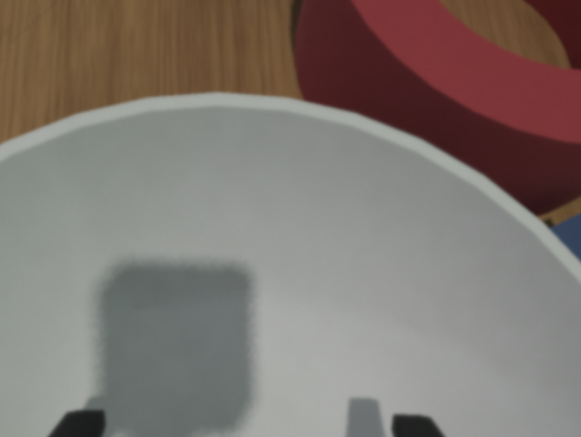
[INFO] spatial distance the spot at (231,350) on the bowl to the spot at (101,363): 0.033 m
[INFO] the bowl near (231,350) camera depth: 0.127 m
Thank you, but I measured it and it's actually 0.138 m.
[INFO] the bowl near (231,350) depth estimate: 0.138 m
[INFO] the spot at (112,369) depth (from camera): 0.13 m
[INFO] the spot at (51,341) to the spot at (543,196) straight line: 0.141 m
